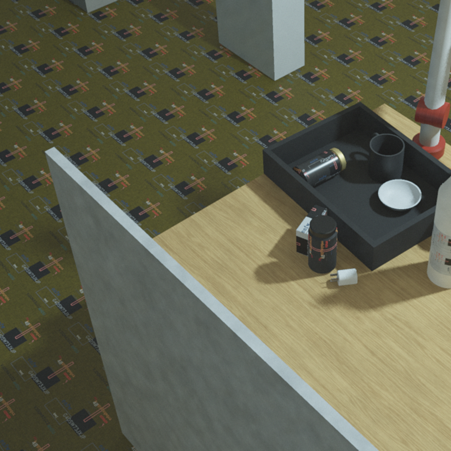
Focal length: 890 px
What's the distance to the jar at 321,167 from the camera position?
The depth is 207 cm.
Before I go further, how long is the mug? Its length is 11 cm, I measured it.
It's 11 cm, as stated.
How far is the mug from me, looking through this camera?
190 cm.
